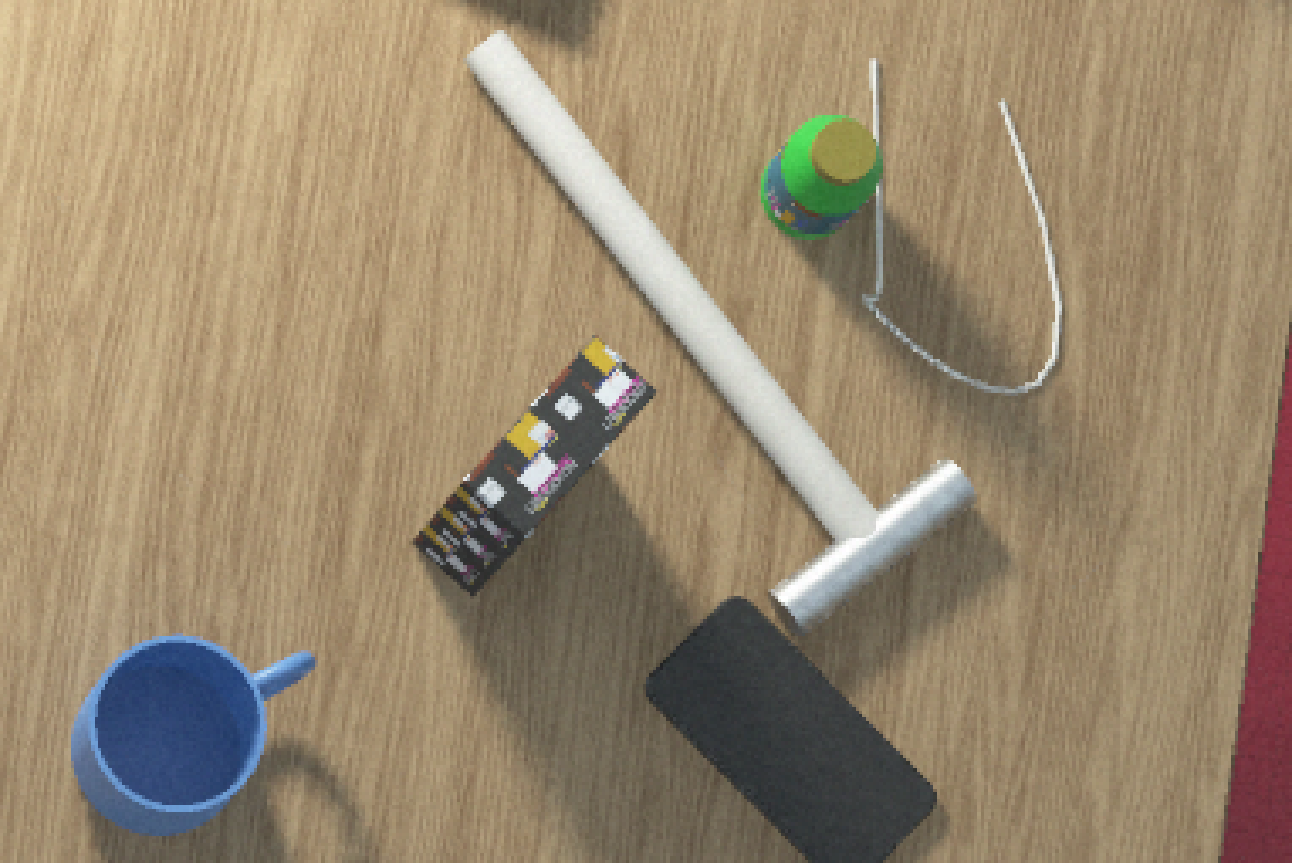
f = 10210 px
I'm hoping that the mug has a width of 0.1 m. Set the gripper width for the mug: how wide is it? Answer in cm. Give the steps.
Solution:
Distance from the camera ≈ 487.4 cm
Opposite edges: (103, 675), (255, 764)
Span in pixels = √((255 - 103)² + (764 - 675)²) = 176 px
Actual span = distance from the camera · span in pixels / focal length = 487.4 · 176 / 10210 = 8.4 cm
